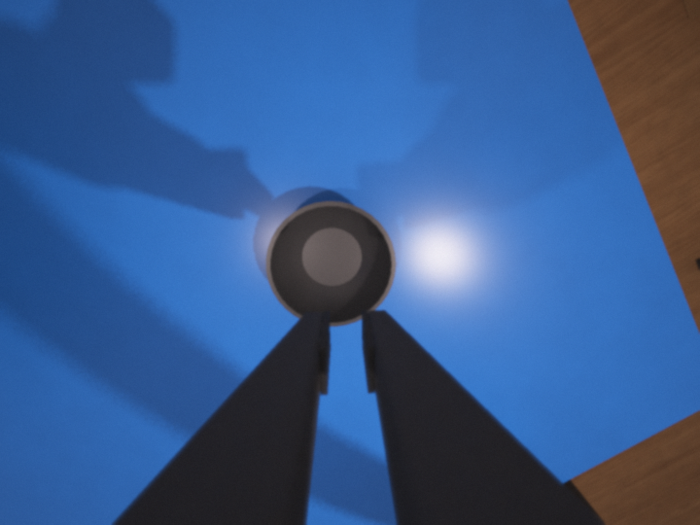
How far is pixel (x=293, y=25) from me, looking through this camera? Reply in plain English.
Close to 0.196 m.
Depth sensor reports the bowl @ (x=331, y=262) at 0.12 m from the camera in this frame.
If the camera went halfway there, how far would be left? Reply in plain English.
That would be 0.06 m.
